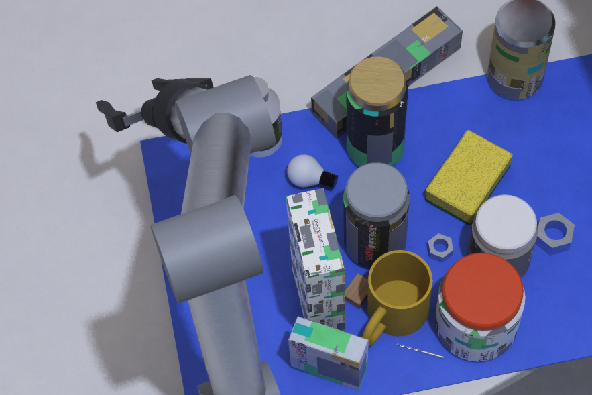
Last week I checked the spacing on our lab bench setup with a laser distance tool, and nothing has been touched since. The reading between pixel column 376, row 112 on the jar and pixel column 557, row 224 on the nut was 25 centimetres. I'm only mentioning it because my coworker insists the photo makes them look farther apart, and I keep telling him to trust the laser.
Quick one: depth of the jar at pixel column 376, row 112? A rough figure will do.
160 centimetres.
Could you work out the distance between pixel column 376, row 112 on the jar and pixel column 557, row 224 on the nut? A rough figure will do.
It comes to 25 centimetres.
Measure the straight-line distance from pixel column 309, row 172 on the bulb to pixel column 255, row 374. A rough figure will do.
I get 35 centimetres.
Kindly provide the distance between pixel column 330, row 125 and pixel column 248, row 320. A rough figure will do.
46 centimetres
